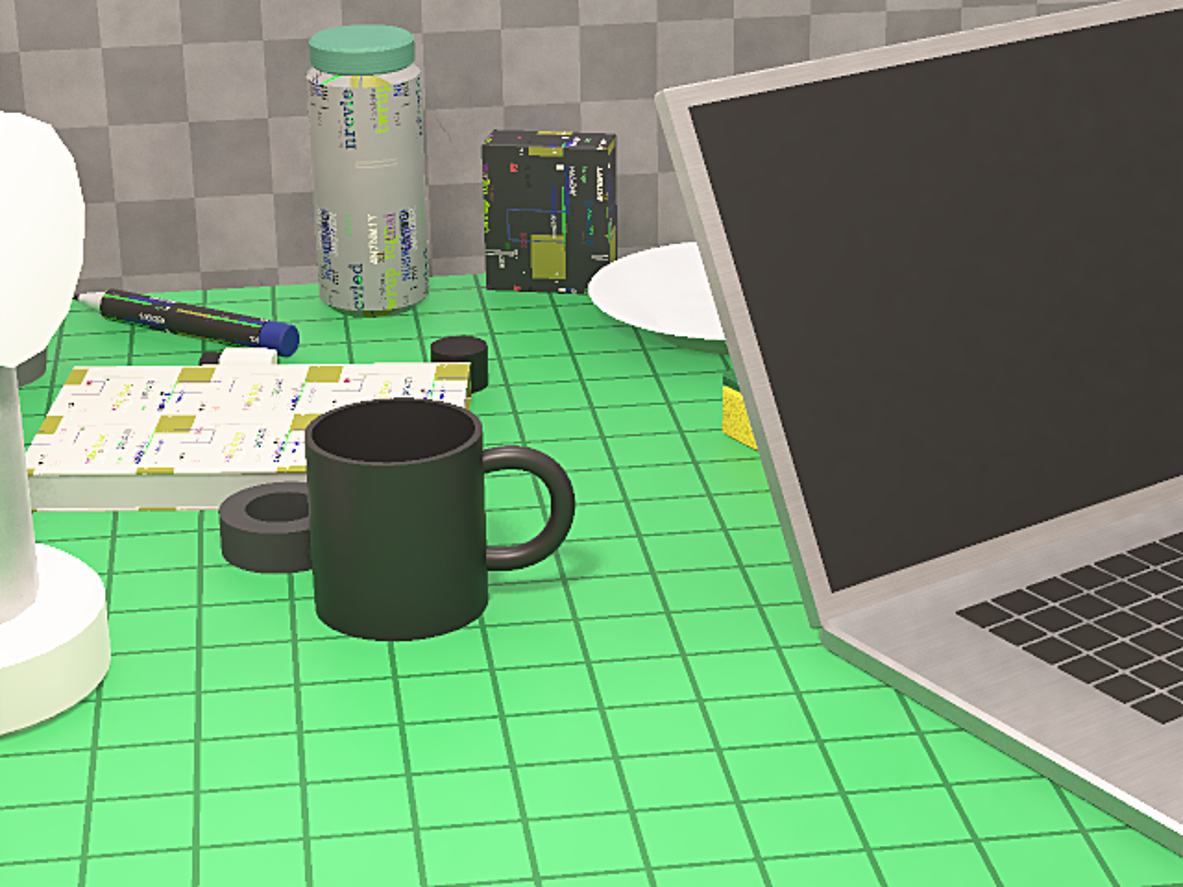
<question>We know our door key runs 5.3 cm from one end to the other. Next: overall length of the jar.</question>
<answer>around 15.5 cm</answer>
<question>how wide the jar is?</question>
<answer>around 5.9 cm</answer>
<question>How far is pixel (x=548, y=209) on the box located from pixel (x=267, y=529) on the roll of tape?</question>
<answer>around 37 cm</answer>
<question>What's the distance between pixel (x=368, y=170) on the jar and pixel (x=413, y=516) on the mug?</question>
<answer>around 38.1 cm</answer>
